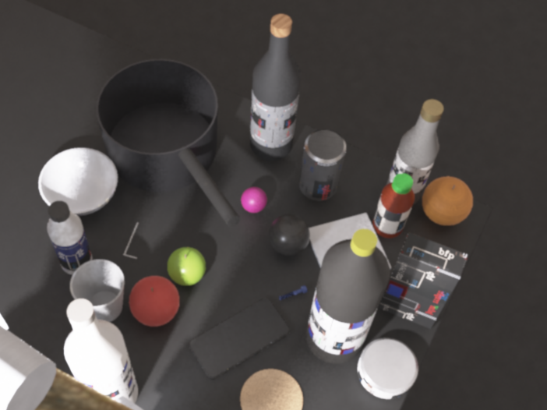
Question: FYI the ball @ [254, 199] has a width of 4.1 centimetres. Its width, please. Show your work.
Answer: Physical size = 4.1 cm (as stated)
No estimate is needed, so the answer is 4.1 cm.
